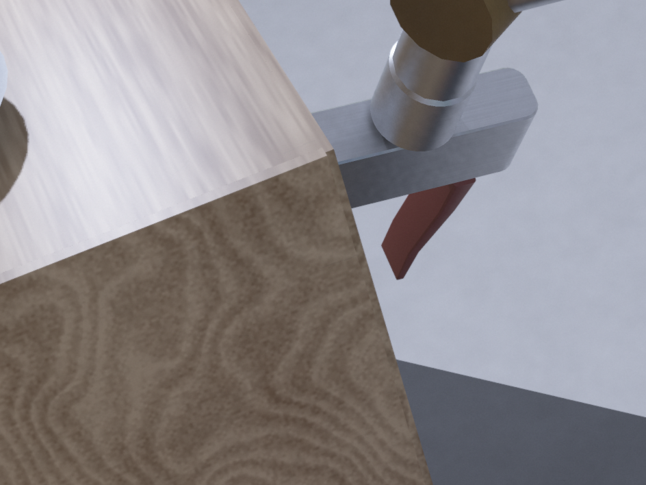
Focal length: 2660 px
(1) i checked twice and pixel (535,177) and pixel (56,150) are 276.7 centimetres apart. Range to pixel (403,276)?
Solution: 194.2 centimetres.
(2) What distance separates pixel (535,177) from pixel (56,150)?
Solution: 276.7 centimetres.
